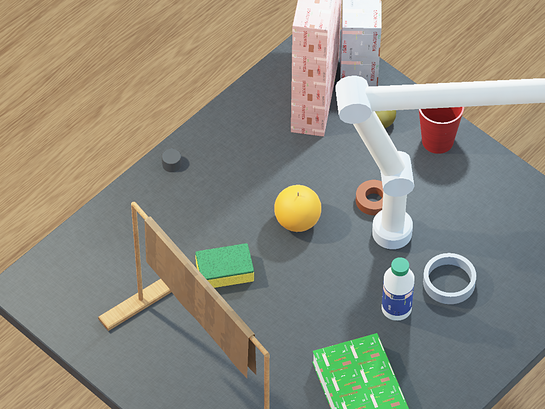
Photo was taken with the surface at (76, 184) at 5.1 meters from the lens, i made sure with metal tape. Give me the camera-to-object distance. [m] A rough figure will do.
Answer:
5.1 meters.
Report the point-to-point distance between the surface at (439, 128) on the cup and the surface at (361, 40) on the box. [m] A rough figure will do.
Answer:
0.2 meters.
